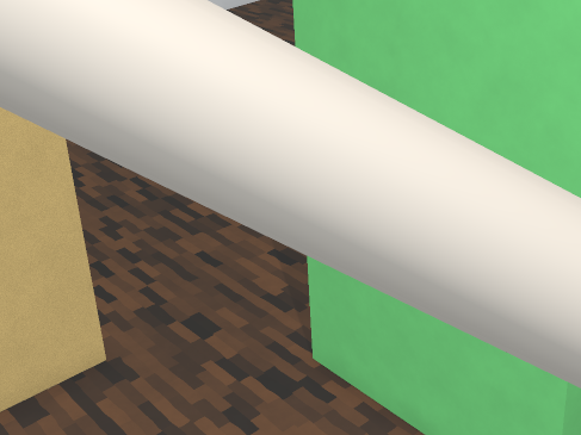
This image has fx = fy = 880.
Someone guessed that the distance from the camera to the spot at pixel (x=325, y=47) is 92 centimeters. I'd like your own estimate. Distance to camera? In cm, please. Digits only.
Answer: 141.1
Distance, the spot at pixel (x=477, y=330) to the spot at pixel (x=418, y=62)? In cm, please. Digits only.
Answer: 103.3
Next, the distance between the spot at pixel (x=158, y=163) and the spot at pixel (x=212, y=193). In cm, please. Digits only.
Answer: 1.8
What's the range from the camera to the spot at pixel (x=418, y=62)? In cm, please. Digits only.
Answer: 126.1
